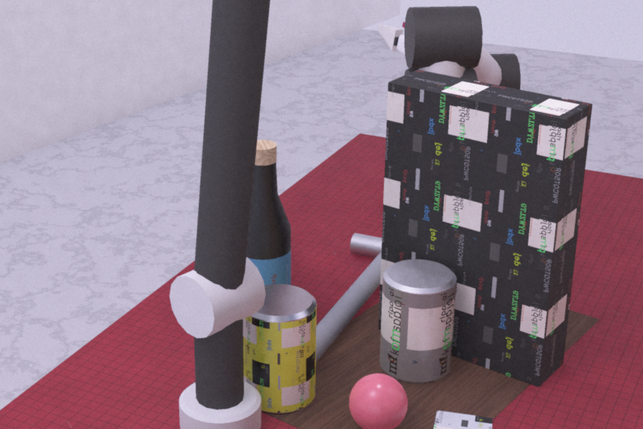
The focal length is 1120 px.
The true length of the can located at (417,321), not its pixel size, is 12.6 cm.
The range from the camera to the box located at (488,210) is 111 cm.
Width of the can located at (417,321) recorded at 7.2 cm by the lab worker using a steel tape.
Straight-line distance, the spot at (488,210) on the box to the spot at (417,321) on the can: 13.1 cm.
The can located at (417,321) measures 7.2 cm across.
